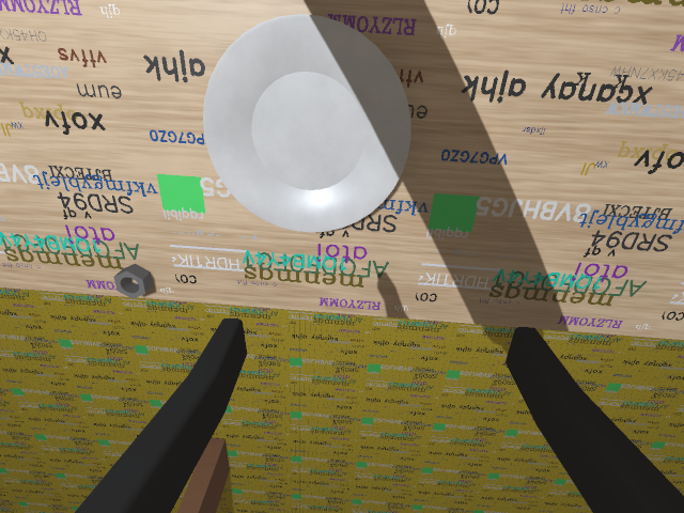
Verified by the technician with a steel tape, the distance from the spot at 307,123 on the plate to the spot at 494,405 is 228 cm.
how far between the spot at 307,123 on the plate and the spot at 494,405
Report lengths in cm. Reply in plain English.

You said it's 228 cm.

